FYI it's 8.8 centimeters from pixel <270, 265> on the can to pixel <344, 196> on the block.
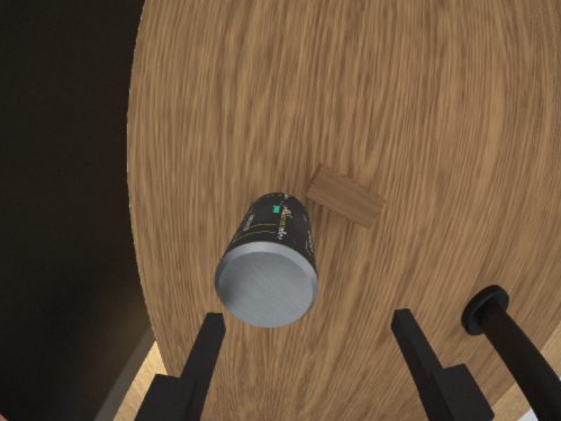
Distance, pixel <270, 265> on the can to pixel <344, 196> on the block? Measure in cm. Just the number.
8.8
